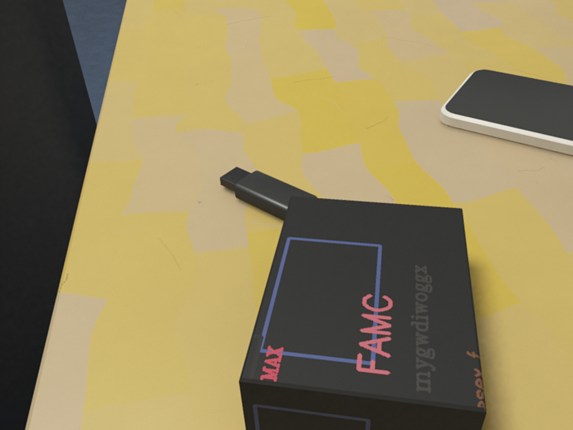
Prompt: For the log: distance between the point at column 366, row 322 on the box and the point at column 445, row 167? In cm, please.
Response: 13.8cm

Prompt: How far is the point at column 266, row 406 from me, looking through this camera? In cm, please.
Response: 15.8cm

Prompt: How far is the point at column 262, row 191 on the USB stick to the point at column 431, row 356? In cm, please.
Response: 12.2cm

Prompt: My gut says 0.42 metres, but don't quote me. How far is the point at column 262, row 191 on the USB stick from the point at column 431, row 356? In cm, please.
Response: 12.2cm

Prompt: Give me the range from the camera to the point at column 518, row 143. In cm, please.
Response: 29.5cm

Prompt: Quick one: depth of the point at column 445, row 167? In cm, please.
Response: 28cm

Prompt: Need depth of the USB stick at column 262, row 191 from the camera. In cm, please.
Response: 25.5cm

